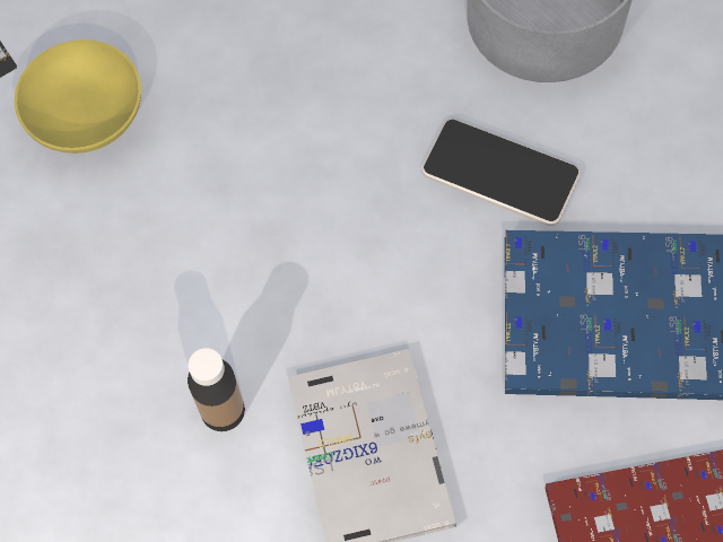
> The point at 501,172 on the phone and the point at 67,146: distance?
about 0.44 m
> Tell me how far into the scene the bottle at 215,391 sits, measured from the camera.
about 1.28 m
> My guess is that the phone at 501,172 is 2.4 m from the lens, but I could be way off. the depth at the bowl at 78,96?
about 1.52 m
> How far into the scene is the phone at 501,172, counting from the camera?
about 1.46 m
